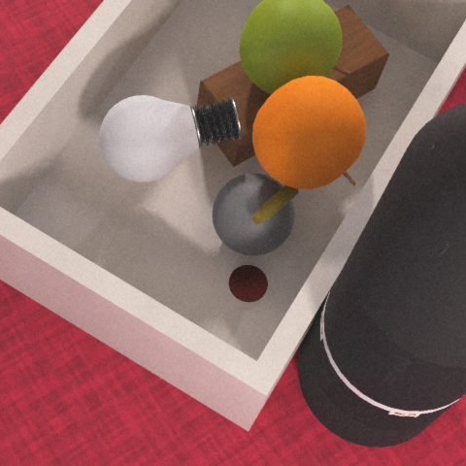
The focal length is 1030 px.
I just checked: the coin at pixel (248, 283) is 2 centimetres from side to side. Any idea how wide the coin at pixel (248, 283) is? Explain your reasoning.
True size = 2.0 cm (from the question)
No estimate is needed, so the answer is 2.0 cm.
